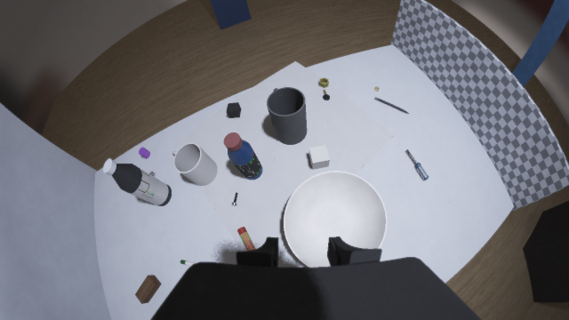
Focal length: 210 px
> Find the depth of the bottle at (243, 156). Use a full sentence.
Relative to the camera, the bottle at (243, 156) sits at a depth of 36 cm.
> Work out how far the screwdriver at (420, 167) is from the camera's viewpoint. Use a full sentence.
Relative to the camera, the screwdriver at (420, 167) sits at a depth of 40 cm.
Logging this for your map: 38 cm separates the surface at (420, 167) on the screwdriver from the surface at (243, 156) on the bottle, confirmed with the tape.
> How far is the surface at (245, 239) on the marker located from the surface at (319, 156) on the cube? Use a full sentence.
The surface at (245, 239) on the marker and the surface at (319, 156) on the cube are 22.1 cm apart.
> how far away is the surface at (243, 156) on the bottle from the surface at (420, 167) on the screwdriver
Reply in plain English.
Straight-line distance, the surface at (420, 167) on the screwdriver to the surface at (243, 156) on the bottle: 38 cm.
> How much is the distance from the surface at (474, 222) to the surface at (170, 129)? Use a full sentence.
The straight-line distance between the surface at (474, 222) and the surface at (170, 129) is 86.3 cm.
